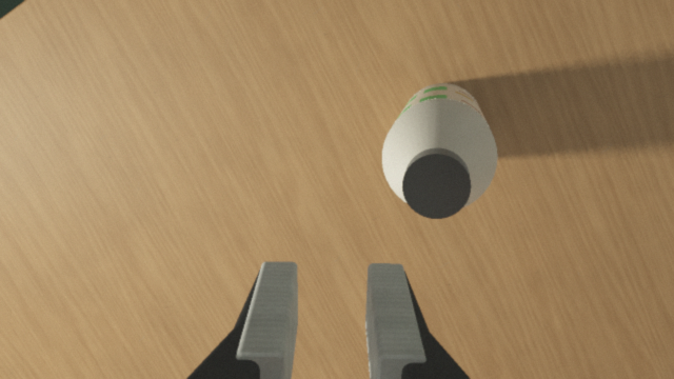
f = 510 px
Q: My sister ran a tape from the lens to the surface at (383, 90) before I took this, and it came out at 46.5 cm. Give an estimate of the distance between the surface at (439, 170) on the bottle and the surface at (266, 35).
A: Straight line: 28 cm.
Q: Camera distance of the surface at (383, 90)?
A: That's given as 46.5 cm.
